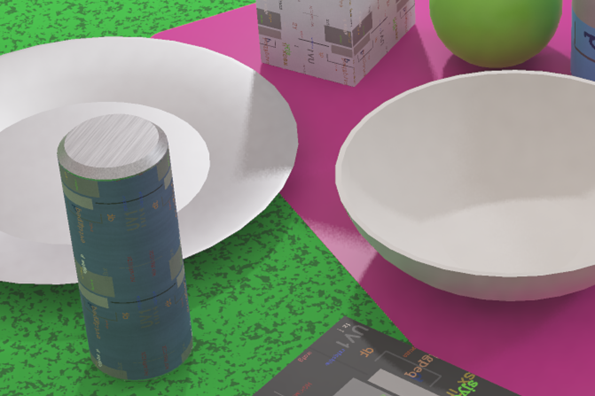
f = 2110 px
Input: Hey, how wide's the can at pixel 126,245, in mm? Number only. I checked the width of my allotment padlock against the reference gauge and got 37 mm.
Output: 52
